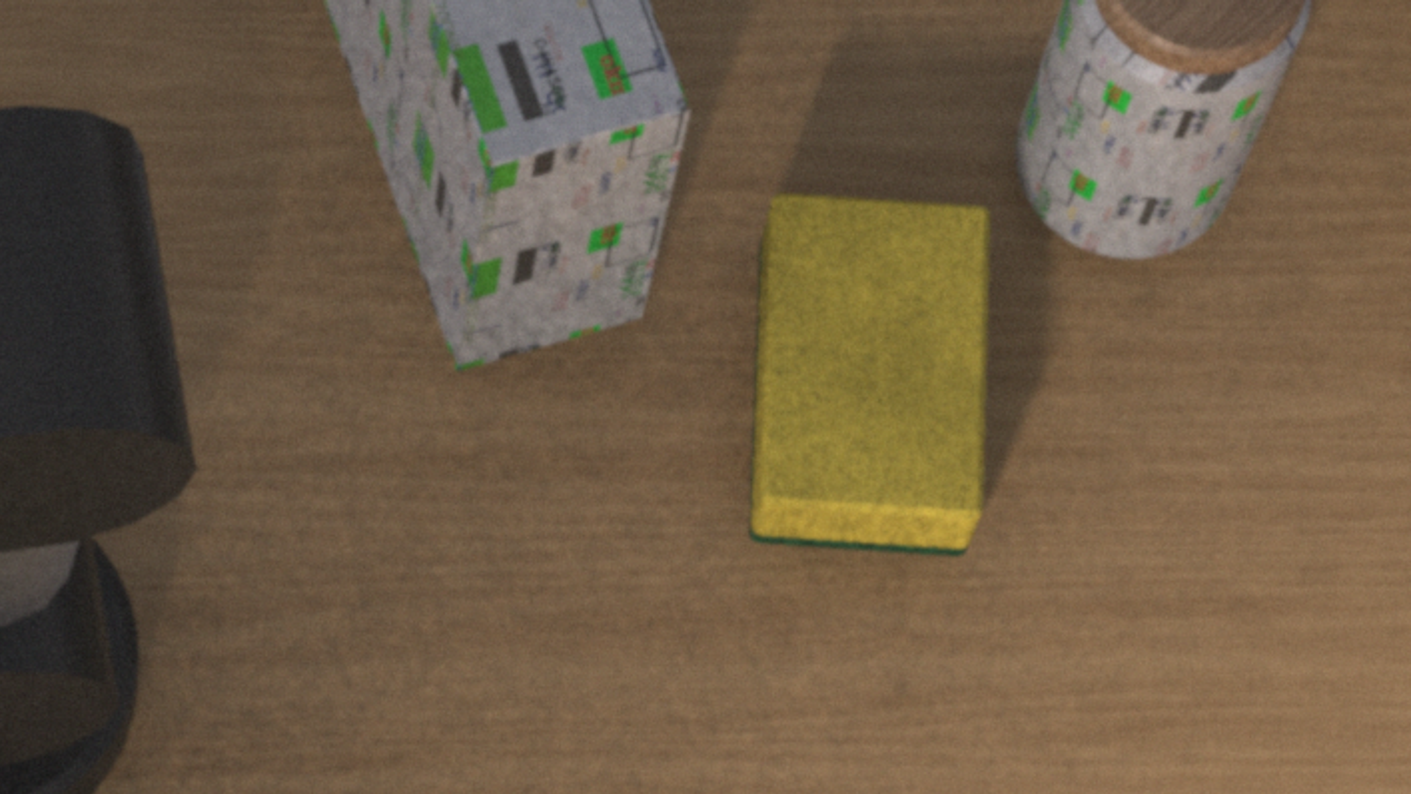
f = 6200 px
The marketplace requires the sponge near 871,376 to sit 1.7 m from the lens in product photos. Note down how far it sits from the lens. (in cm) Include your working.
True size ≈ 11.1 cm
Endpoints: (864, 548), (877, 199)
Size in pixels = √((877 - 864)² + (548 - 199)²) = 349 px
Depth = focal length × true size / size in pixels = 6200 × 11.1 / 349 = 197.2 cm
